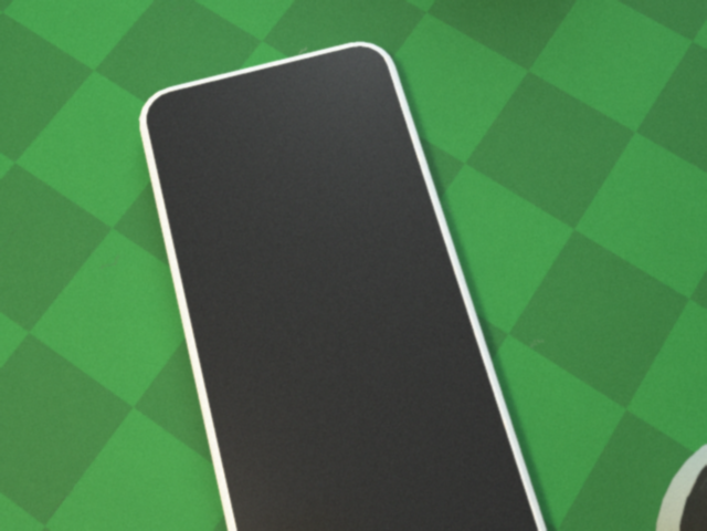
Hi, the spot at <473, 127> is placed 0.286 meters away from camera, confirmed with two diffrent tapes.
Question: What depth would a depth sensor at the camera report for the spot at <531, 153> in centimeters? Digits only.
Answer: 28.3

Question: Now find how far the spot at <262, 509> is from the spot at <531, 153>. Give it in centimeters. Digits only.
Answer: 14.8

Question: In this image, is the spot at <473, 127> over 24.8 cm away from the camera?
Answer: Yes.

